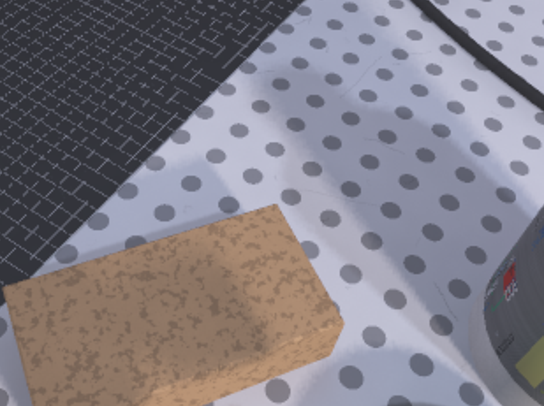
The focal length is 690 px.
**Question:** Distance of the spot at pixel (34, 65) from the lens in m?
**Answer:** The spot at pixel (34, 65) sits about 1.447 metres away.

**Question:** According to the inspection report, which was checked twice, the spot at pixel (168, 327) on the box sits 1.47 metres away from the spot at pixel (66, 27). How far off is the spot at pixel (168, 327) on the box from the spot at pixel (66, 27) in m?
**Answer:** You said it's 1.47 metres.

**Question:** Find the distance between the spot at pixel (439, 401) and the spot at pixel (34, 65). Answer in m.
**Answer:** It comes to 1.393 metres.

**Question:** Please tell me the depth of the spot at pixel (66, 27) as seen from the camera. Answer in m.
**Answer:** That's 1.533 metres.

